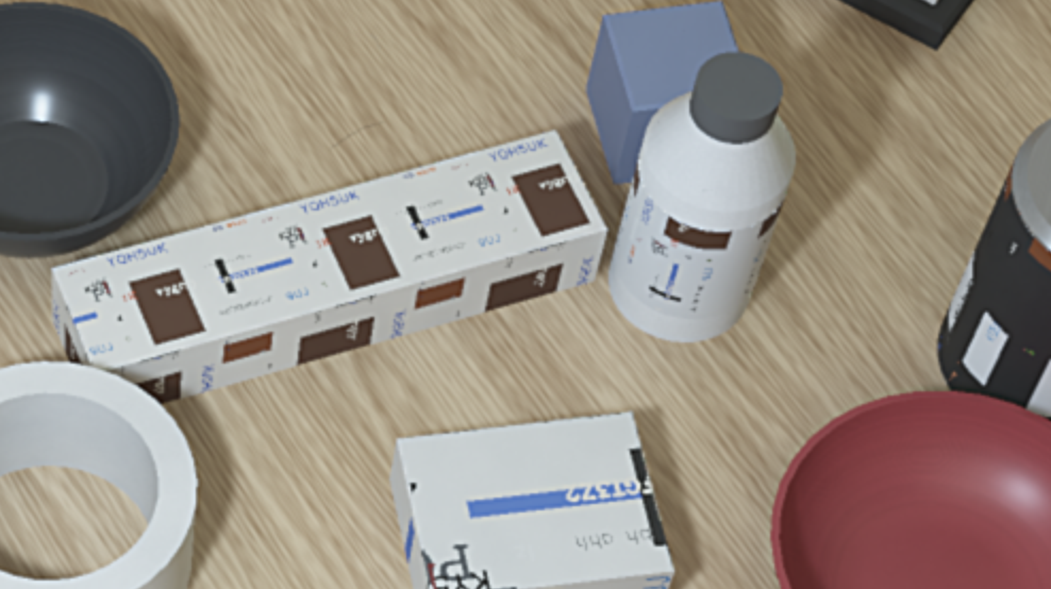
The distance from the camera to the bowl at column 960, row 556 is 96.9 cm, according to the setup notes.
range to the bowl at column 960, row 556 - 96.9 cm
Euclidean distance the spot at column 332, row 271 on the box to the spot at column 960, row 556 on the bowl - 22.1 cm
